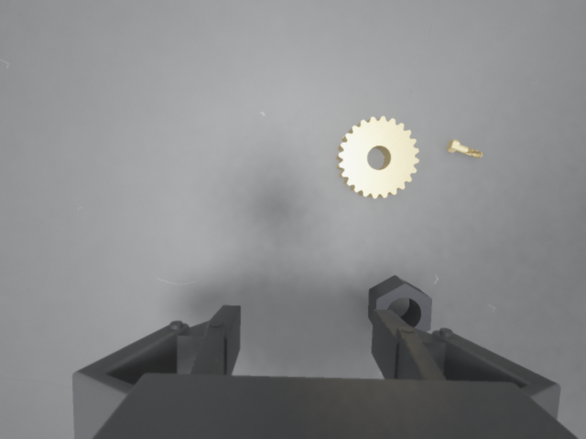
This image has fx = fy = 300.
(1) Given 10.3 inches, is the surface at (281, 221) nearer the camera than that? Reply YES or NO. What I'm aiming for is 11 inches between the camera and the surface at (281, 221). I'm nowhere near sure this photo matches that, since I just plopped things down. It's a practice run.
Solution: YES.
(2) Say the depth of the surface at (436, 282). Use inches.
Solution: Approximately 8.9 inches.
